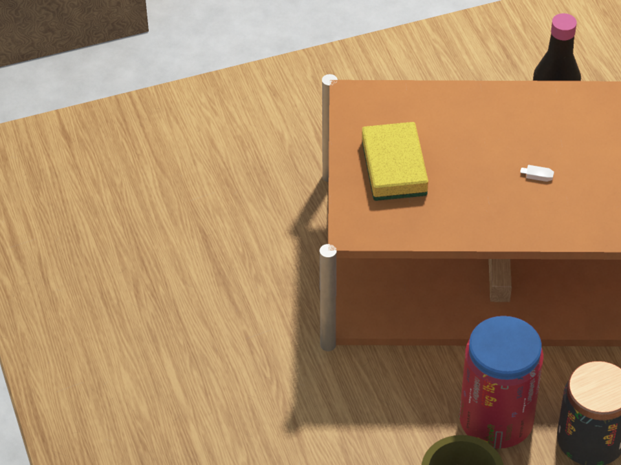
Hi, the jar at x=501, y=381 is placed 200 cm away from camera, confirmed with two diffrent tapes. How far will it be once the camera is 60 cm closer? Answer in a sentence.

That would be 140 cm.

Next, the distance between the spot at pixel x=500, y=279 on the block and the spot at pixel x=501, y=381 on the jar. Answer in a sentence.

Measured in 3D, the distance from the spot at pixel x=500, y=279 on the block to the spot at pixel x=501, y=381 on the jar is 23 cm.

